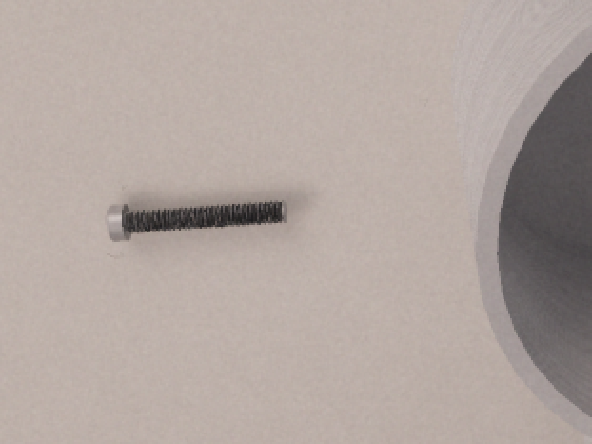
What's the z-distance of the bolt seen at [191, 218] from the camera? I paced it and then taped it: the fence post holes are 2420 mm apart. 234 mm
